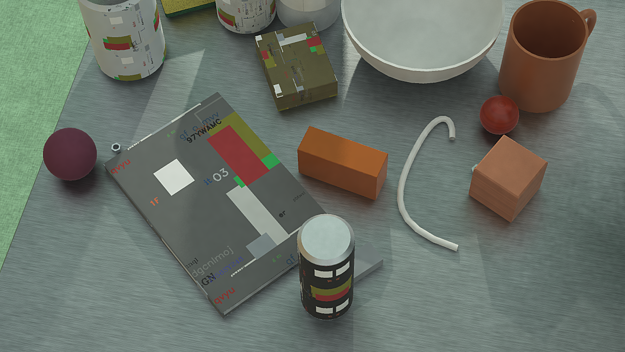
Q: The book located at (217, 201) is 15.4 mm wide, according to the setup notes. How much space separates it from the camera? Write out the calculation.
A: 15.4 mm can't be right, so I'll go by the picture.
True span ≈ 15.4 cm
Endpoints: (164, 243), (274, 155)
Apparent span = √((274 − 164)² + (243 − 155)²) = 141 px
Focal length ≈ 1080 px
Depth = focal length × true span / apparent span = 1080 × 15.4 / 141 = 118.0 cm
